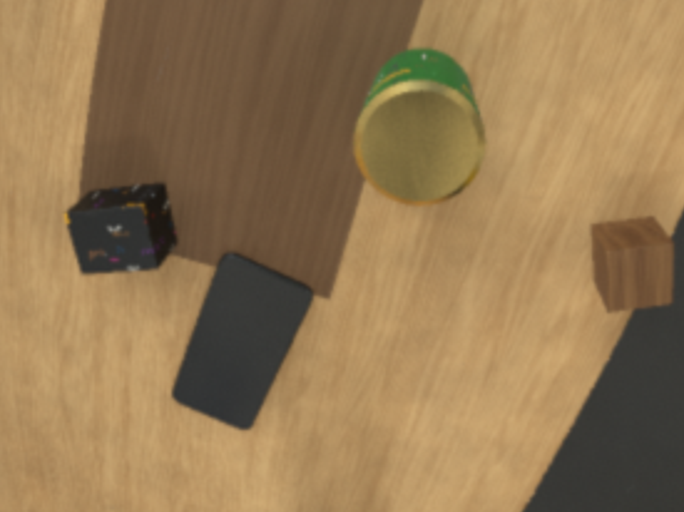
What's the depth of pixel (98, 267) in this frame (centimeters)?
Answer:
46.6
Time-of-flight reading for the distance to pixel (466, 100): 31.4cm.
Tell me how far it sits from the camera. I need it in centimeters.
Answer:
31.4
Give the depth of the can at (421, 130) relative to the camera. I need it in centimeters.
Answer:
32
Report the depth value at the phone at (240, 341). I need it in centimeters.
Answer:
52.7
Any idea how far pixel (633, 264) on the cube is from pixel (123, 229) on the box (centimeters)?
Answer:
35.1
